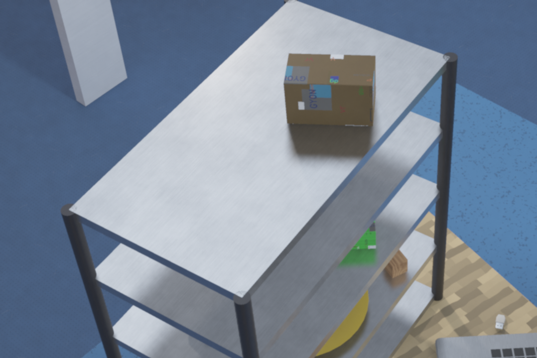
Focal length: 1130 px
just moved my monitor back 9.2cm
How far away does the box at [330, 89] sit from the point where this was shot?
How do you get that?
Real size: about 11.9 cm
Edges: (284, 88), (375, 90)
Size in pixels = sqrt((375 - 284)^2 + (90 - 88)^2) = 91 px
Depth = focal length * real size / size in pixels = 1130 * 11.9 / 91 = 147.8 cm
